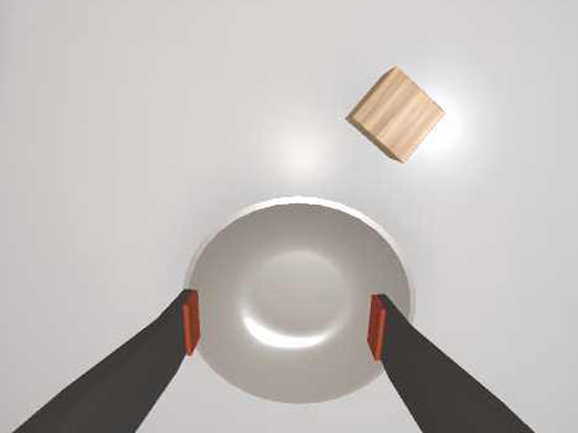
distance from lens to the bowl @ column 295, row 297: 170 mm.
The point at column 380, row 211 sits 162 mm from the camera.
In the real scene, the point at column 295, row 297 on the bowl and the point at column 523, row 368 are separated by 143 mm, point to point.
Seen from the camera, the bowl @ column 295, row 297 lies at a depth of 170 mm.
